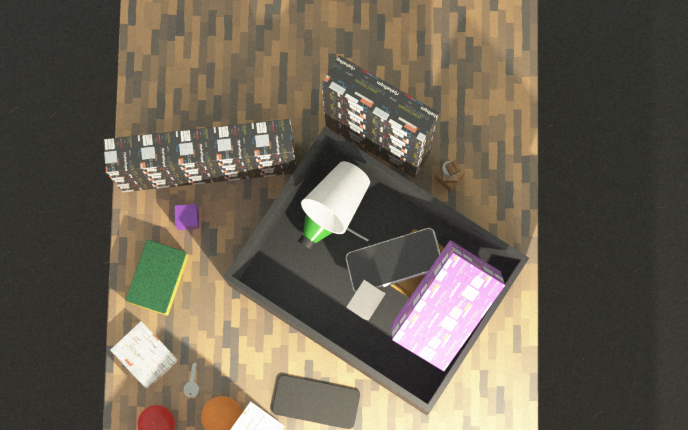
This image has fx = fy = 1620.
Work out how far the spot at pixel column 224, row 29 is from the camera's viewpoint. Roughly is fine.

about 283 cm

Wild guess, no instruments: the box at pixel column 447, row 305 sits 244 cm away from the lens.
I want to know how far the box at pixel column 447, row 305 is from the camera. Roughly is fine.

about 257 cm

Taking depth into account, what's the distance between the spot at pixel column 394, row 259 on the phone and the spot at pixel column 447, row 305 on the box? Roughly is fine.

about 15 cm

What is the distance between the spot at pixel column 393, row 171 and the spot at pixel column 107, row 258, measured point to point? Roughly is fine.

about 118 cm

